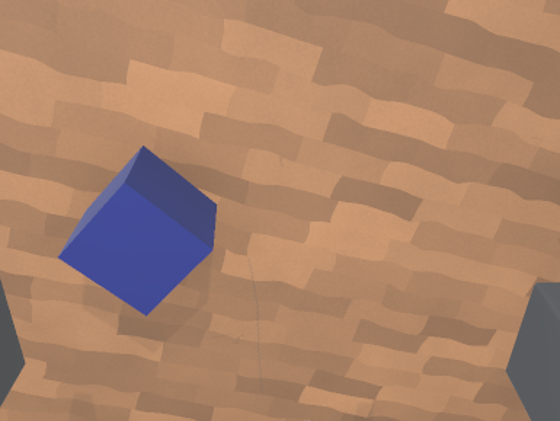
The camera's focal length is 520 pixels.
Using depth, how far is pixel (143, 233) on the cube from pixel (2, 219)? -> about 0.055 m
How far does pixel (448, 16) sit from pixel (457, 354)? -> about 0.119 m
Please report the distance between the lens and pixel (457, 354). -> about 0.191 m
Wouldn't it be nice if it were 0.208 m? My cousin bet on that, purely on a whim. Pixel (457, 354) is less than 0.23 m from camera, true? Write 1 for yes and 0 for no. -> 1
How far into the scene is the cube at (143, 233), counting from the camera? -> about 0.13 m
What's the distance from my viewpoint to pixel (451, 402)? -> about 0.202 m
